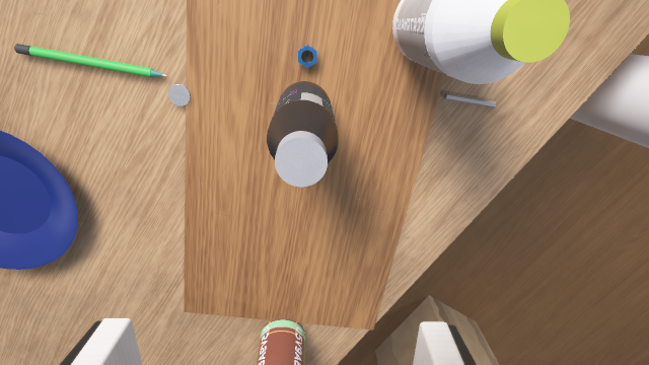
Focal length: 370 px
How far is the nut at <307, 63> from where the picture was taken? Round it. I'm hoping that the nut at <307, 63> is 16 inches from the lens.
12 inches
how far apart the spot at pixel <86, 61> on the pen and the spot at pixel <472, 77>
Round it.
12 inches
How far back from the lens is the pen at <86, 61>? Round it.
12 inches
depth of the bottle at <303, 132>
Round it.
8 inches
